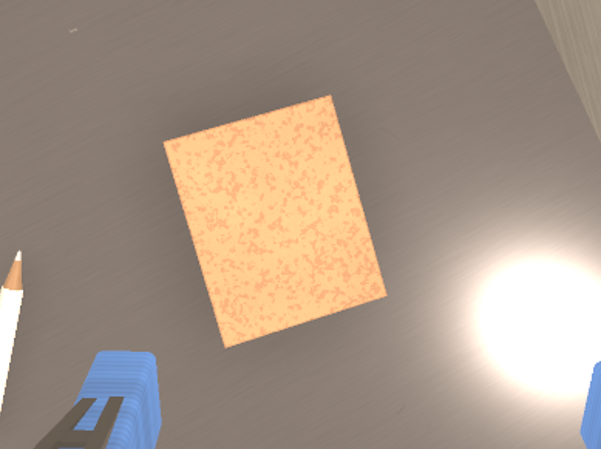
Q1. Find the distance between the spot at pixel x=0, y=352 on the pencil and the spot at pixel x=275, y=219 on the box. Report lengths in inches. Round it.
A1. 6 inches

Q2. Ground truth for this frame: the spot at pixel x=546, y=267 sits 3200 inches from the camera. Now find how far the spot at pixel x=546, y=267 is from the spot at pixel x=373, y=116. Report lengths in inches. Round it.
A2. 5 inches

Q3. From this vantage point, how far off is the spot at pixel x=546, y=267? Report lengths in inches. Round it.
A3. 3200 inches can't be right. It looks like about 16 inches.

